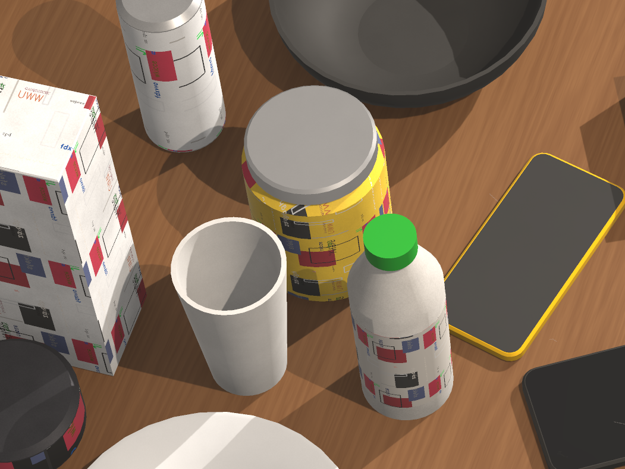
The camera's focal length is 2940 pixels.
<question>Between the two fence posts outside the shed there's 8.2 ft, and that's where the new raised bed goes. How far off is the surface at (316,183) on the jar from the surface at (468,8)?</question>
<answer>Around 0.8 ft, point to point.</answer>
